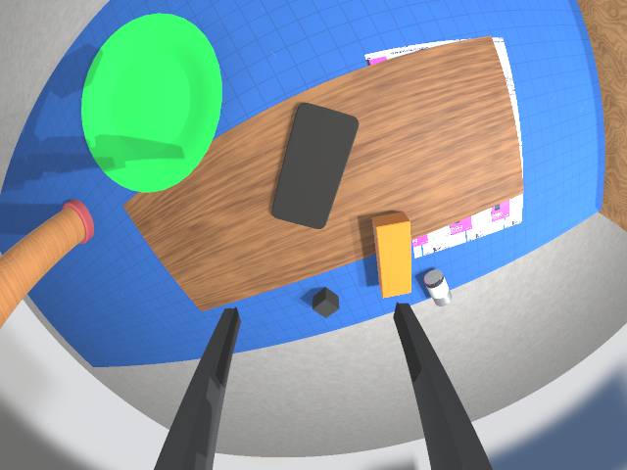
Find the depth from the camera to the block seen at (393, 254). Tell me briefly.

Roughly 34 centimetres.

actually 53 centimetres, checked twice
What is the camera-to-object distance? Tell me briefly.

From what you told me, 53 centimetres.

